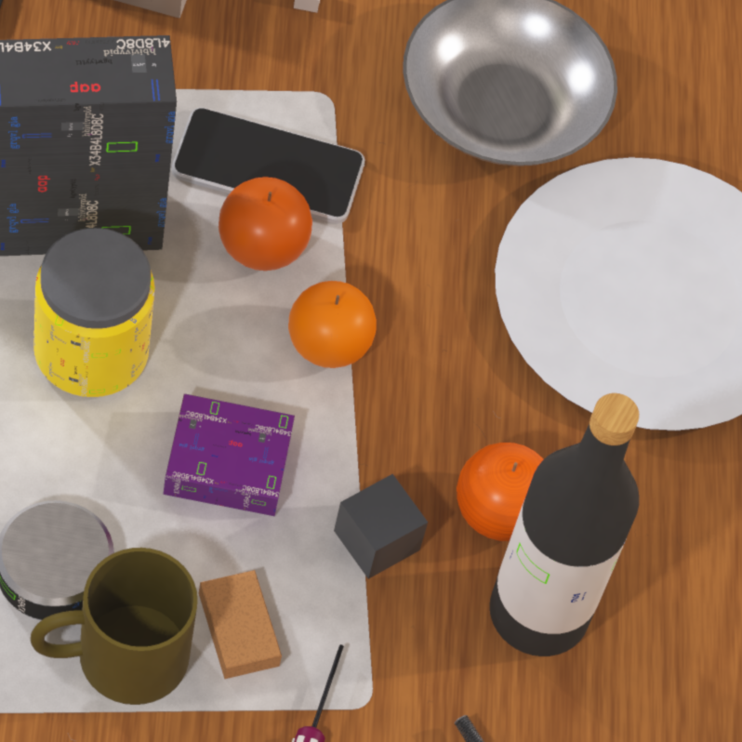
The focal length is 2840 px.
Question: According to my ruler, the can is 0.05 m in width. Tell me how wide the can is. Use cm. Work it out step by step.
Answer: Physical size = 5.0 cm (as stated)
No estimate is needed, so the answer is 5.0 cm.
